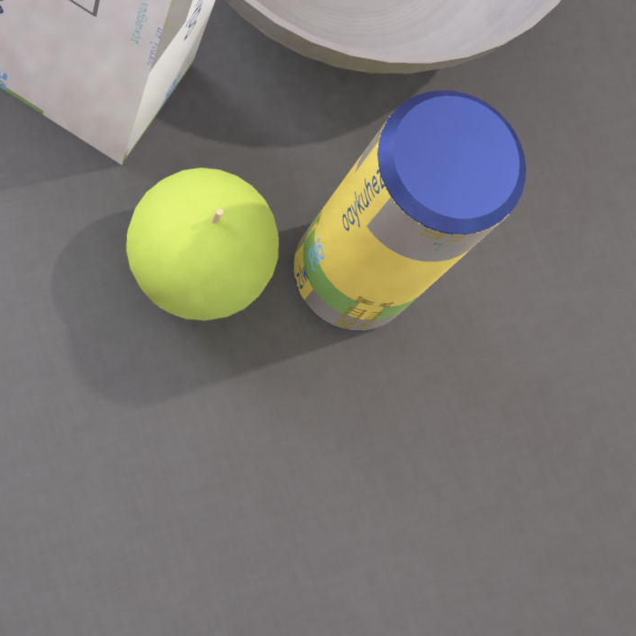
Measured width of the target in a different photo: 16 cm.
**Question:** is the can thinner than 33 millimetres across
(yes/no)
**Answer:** No.

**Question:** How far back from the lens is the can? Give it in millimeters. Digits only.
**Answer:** 470

